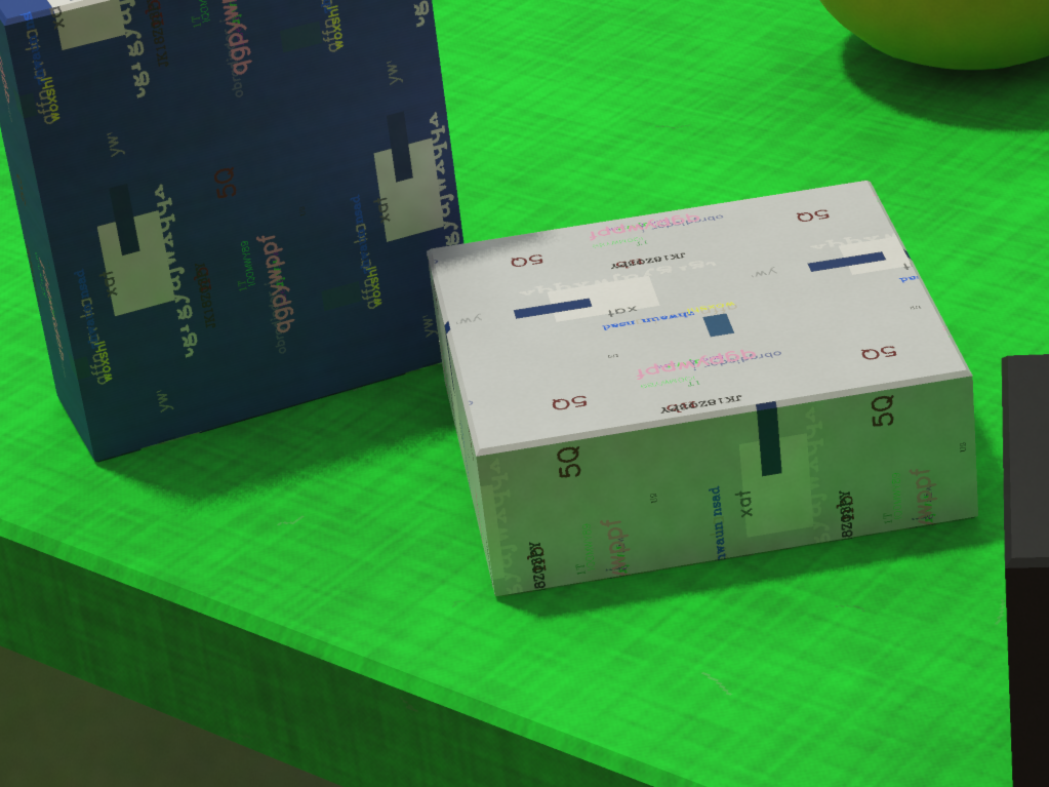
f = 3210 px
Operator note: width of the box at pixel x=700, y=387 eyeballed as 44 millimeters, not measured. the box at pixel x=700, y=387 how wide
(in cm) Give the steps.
Depth ~ 53.3 cm
Opposite edges: (456, 424), (953, 342)
Size in the image = sqrt((953 - 456)**2 + (424 - 342)**2) = 504 px
Real size = depth * size in the image / focal length = 53.3 * 504 / 3210 = 8.4 cm
